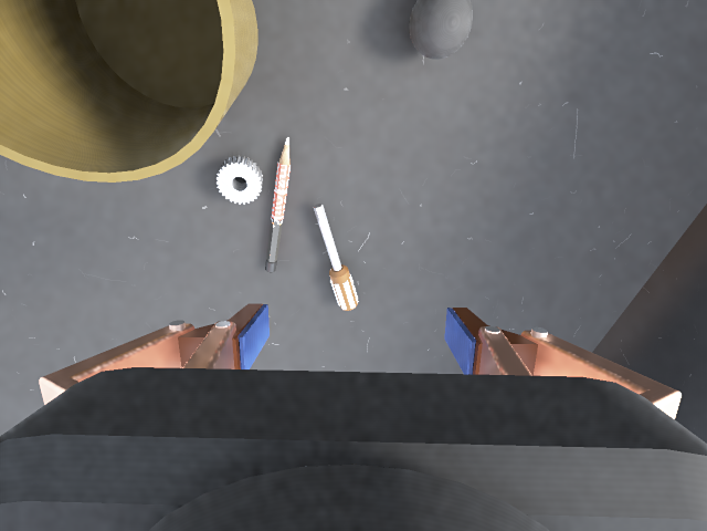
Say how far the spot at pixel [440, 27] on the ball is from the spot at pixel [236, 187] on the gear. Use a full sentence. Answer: The distance from the spot at pixel [440, 27] on the ball to the spot at pixel [236, 187] on the gear is 14.4 cm.
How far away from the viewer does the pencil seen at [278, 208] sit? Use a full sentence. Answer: The depth of the pencil seen at [278, 208] is 22.4 cm.
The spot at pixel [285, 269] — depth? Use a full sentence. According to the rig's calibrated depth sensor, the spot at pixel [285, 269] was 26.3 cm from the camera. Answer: The camera sees the spot at pixel [285, 269] at a depth of 26.3 cm.
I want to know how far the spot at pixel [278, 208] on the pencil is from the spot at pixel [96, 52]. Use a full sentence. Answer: The straight-line distance between the spot at pixel [278, 208] on the pencil and the spot at pixel [96, 52] is 11.9 cm.
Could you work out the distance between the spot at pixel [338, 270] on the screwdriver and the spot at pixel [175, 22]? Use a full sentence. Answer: The straight-line distance between the spot at pixel [338, 270] on the screwdriver and the spot at pixel [175, 22] is 17.5 cm.
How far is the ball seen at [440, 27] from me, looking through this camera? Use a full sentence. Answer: In camera coordinates, the ball seen at [440, 27] has a depth of 16 cm.
